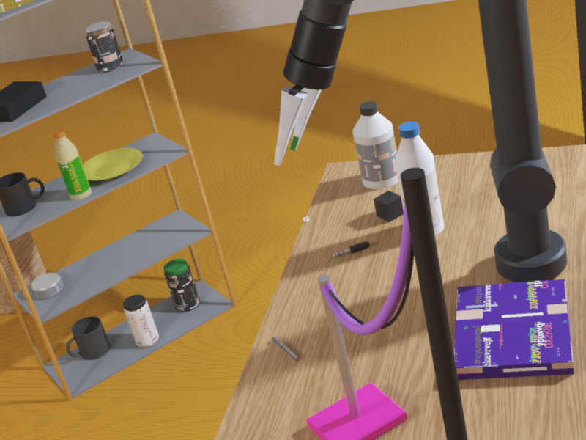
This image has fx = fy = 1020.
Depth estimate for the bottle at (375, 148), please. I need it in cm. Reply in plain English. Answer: Looks like 174 cm.
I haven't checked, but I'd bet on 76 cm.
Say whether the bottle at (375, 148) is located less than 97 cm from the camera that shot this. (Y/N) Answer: N
